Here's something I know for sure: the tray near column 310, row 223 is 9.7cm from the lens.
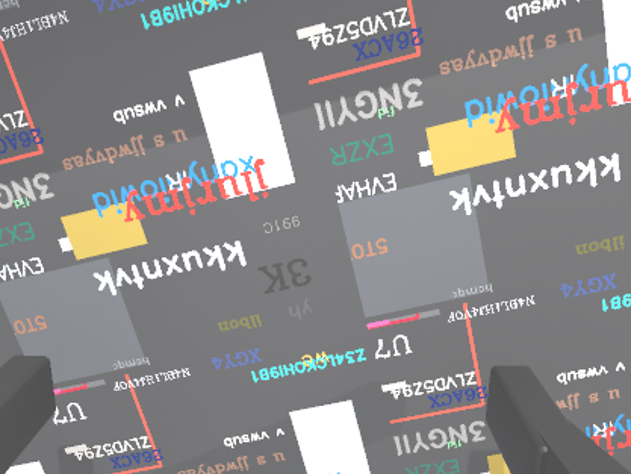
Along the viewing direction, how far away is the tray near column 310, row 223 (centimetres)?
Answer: 9.7cm.
